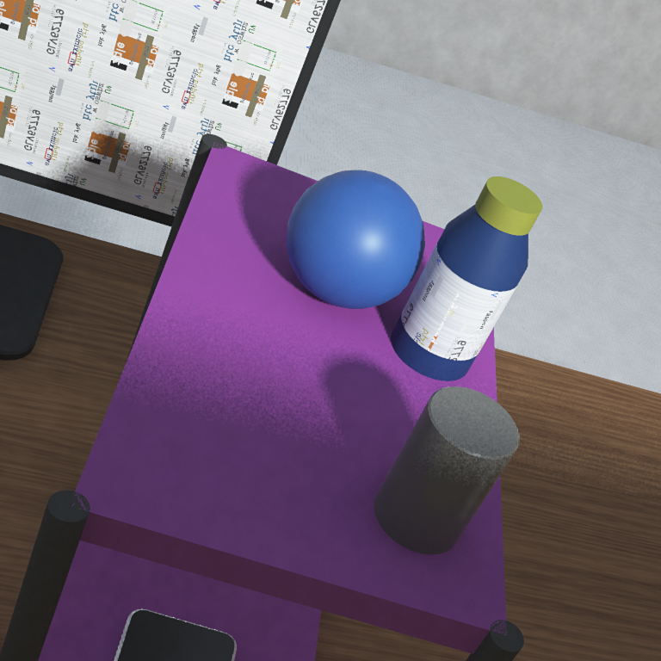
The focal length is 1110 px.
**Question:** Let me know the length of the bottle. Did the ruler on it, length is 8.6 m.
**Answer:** Roughly 0.11 m. The 8.6 m figure must have the wrong number or unit.

